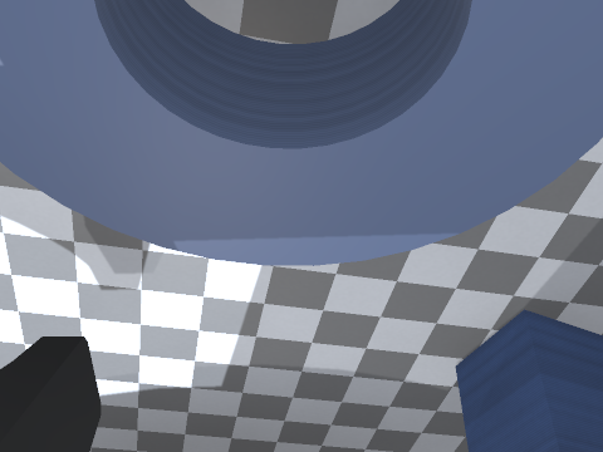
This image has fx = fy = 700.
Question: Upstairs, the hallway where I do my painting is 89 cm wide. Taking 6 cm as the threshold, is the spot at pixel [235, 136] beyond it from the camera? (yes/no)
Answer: Yes.

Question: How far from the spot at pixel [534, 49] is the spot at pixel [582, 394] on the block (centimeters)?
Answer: 7.3 cm.

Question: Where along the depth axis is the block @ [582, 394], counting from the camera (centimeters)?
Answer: 11.5 cm.

